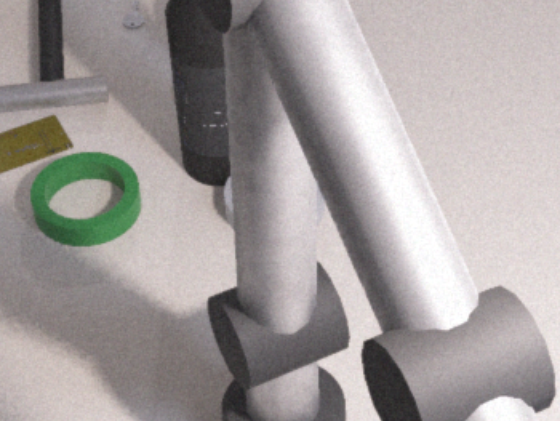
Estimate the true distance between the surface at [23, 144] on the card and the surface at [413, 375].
That's roughly 0.81 meters.
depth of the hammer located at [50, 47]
It's about 1.688 meters away.
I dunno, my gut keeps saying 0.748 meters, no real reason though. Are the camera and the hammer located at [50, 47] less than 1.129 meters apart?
no
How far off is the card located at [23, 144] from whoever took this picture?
Around 1.624 meters.
